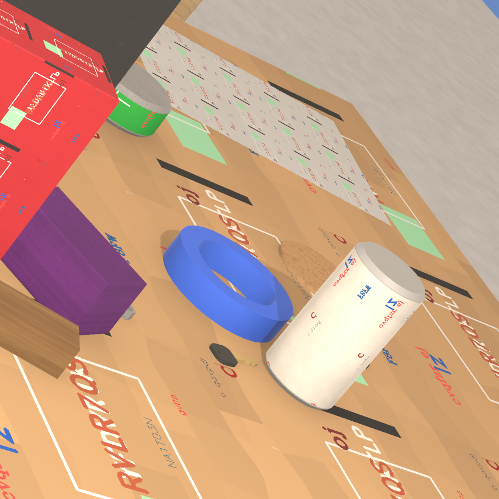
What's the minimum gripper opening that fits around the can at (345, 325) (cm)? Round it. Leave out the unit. 7
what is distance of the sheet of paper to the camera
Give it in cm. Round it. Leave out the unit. 210
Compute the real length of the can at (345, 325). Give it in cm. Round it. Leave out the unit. 13
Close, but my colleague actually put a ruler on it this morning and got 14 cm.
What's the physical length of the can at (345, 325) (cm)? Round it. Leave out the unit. 14
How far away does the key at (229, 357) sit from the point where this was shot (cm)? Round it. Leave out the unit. 164
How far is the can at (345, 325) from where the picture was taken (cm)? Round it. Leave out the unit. 164
